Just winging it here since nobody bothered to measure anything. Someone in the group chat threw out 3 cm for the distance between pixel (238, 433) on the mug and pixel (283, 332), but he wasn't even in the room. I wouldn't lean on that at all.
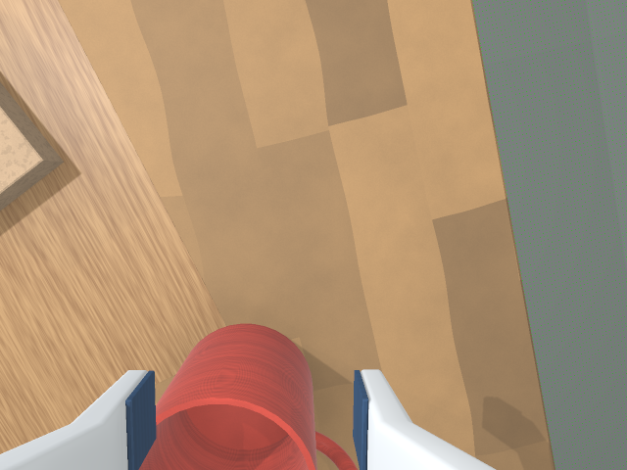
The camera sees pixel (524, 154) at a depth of 118 cm.
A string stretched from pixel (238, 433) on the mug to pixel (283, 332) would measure 8 cm.
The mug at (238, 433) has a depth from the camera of 33 cm.
